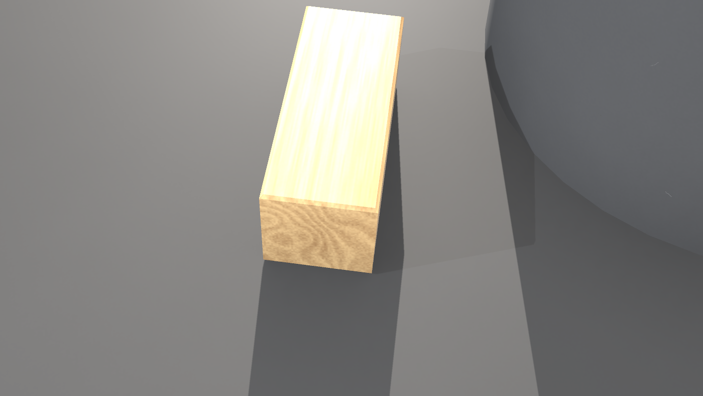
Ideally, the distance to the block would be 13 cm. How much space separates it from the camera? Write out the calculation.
True size ≈ 3.0 cm
Edges: (275, 130), (388, 145)
Size in the image = √((388 − 275)² + (145 − 130)²) = 114 px
Focal length ≈ 860 px
Depth = focal length × true size / size in the image = 860 × 3.0 / 114 = 22.6 cm
